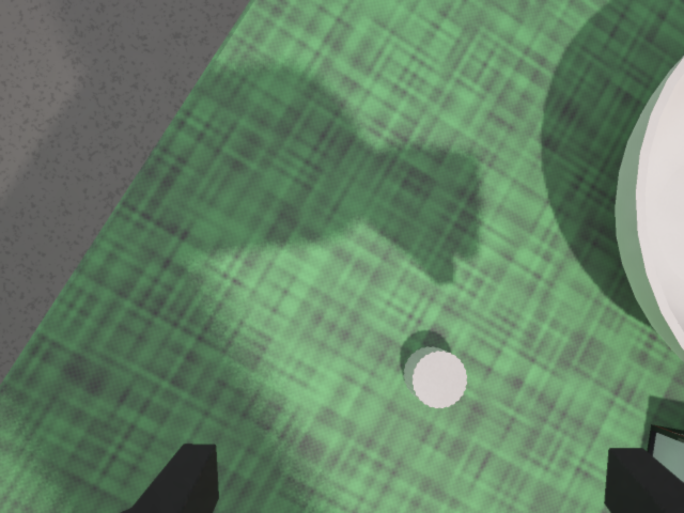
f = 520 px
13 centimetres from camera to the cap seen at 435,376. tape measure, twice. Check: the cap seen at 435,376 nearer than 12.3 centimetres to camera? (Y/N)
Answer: N
